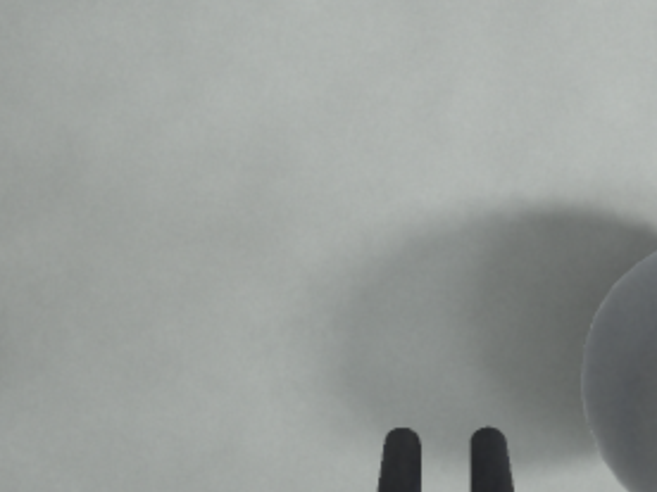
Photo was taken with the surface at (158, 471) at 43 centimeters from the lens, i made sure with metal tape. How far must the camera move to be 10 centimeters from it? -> 33 centimeters
